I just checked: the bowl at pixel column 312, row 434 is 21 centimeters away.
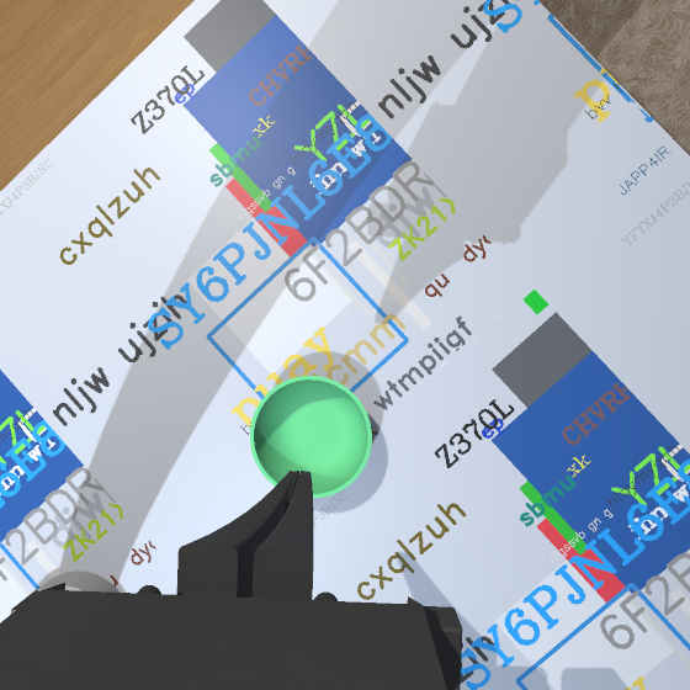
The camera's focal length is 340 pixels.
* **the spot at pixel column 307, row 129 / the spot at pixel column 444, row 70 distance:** 9.2 centimeters.
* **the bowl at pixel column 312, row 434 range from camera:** 21 centimeters.
